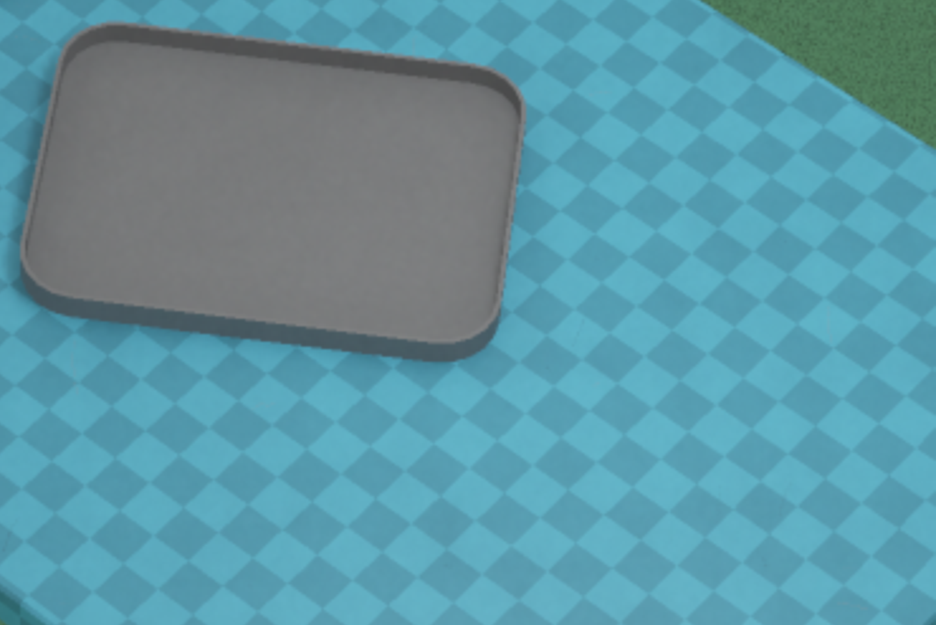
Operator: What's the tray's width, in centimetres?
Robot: Approximately 25cm.
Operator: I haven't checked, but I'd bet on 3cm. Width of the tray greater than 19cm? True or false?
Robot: True.
